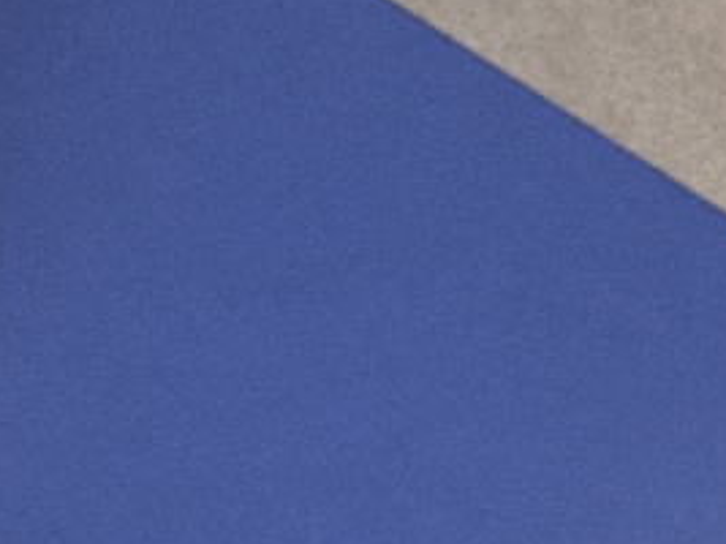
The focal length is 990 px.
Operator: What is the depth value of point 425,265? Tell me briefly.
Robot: Depth: 31.4 cm.
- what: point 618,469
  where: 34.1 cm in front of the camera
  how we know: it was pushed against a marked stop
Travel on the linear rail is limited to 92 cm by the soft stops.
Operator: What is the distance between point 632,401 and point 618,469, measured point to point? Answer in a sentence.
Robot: I get 2.4 cm.
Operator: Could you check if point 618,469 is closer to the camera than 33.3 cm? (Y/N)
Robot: N
